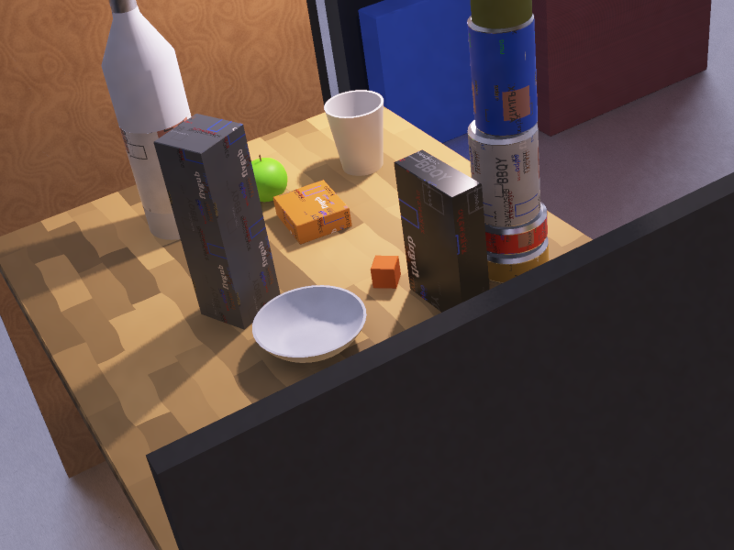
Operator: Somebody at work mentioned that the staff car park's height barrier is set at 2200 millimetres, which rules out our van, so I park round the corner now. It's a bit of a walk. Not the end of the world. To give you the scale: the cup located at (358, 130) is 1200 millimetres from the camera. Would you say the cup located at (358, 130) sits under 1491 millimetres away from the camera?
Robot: Yes.
